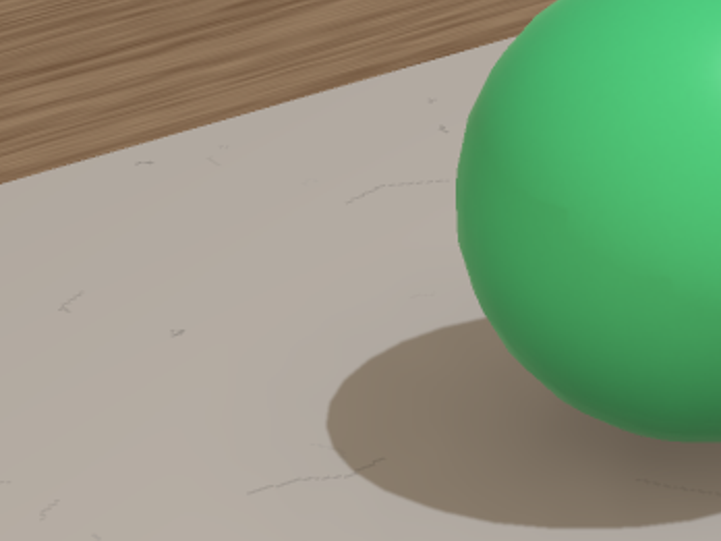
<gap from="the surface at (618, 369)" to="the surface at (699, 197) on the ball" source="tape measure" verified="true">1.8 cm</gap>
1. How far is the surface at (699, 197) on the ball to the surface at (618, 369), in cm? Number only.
1.8
